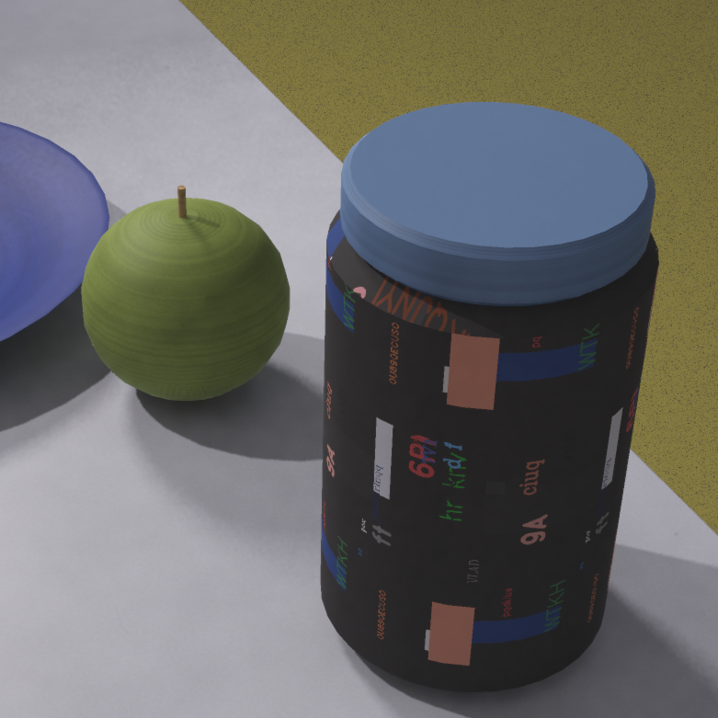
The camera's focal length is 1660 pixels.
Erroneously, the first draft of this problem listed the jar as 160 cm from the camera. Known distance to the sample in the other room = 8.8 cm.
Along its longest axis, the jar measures 14.9 cm.
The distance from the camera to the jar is 36.8 cm.
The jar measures 7.5 cm across.
